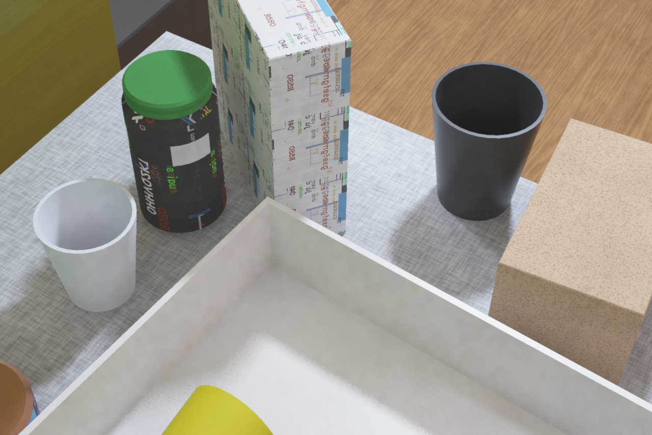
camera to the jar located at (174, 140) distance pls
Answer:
77.9 centimeters.
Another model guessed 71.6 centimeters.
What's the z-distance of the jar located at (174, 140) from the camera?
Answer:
77.9 centimeters.
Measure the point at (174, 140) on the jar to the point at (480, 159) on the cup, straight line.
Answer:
23.2 centimeters.
